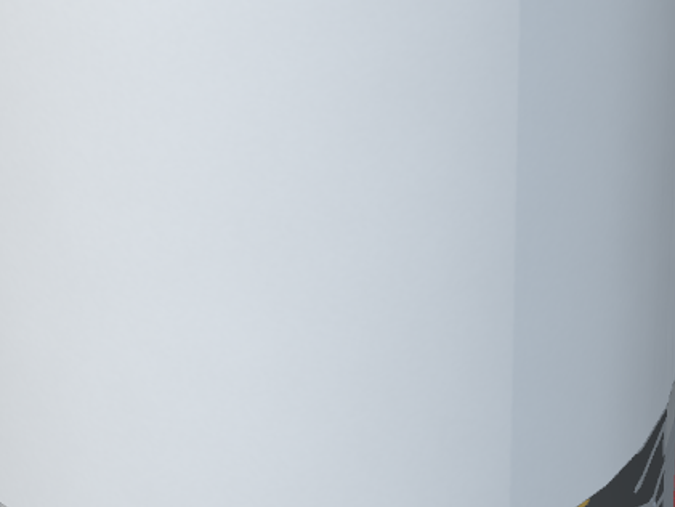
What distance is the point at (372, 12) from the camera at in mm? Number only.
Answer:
466
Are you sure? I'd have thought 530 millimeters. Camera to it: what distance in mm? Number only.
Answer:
466
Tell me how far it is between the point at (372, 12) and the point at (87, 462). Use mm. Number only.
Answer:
70
